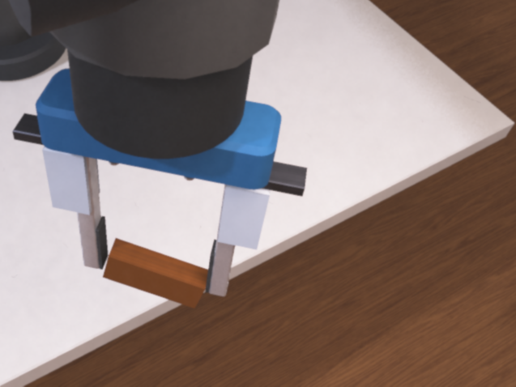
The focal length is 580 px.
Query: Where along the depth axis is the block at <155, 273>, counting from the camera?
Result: About 321 millimeters.
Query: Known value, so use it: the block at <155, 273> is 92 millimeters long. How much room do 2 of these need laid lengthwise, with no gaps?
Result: That would be 184 millimeters.
